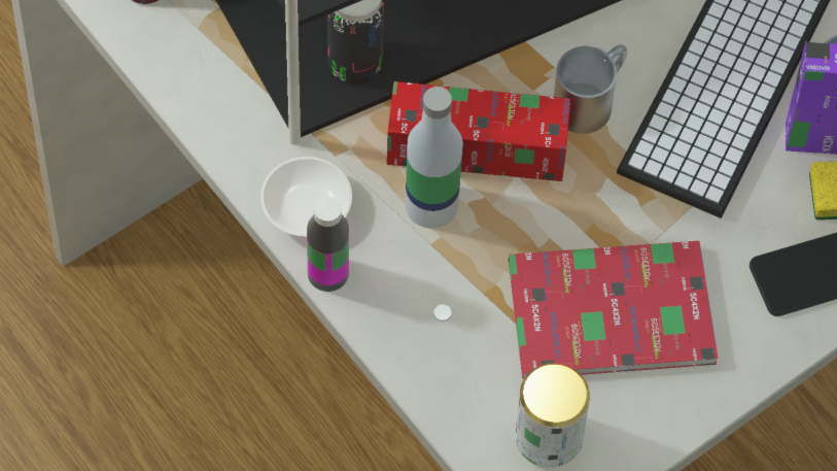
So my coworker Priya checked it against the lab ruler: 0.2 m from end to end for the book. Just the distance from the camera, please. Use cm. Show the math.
Actual size: about 20.0 cm, as given
Endpoints: (514, 316), (708, 302)
Size in pixels = sqrt((708 - 514)^2 + (316 - 302)^2) = 195 px
Focal length: about 3010 px
Depth = focal length * actual size / size in pixels = 3010 * 20.0 / 195 = 308.7 cm
